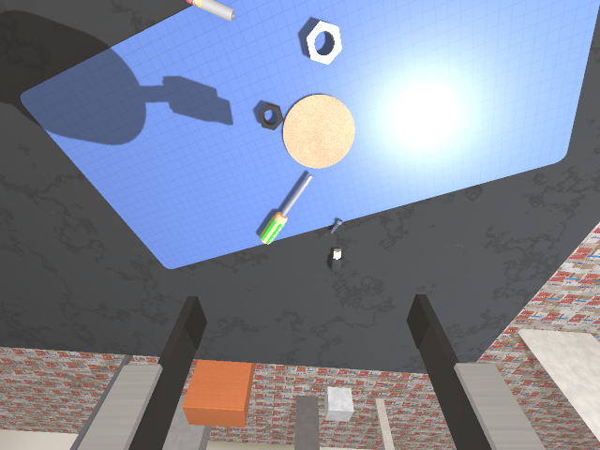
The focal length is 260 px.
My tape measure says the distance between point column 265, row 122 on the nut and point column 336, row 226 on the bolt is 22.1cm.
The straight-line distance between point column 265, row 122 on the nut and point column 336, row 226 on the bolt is 22.1cm.
